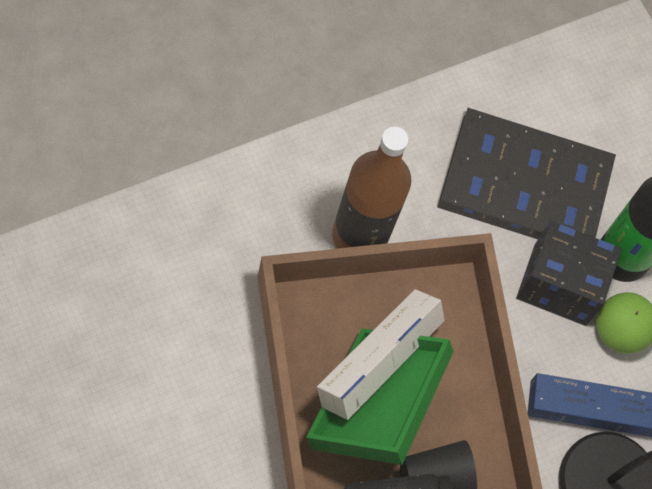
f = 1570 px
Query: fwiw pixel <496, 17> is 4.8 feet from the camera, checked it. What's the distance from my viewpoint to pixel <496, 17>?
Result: 4.8 feet
